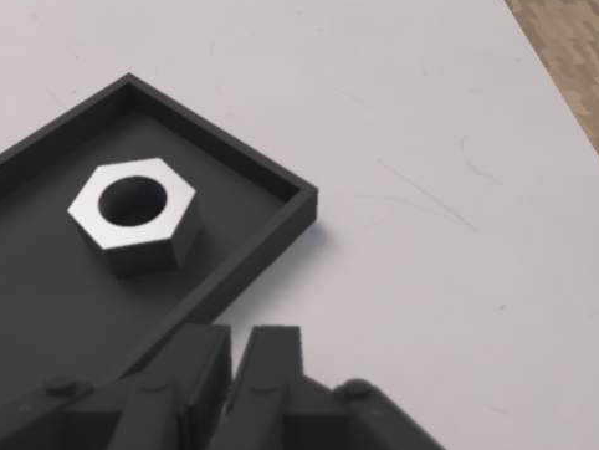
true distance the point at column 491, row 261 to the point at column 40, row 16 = 17.5 centimeters.
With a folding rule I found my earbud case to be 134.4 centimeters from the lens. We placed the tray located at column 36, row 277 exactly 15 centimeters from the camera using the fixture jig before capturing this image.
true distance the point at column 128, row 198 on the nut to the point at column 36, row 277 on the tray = 2.9 centimeters.
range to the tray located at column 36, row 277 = 15 centimeters.
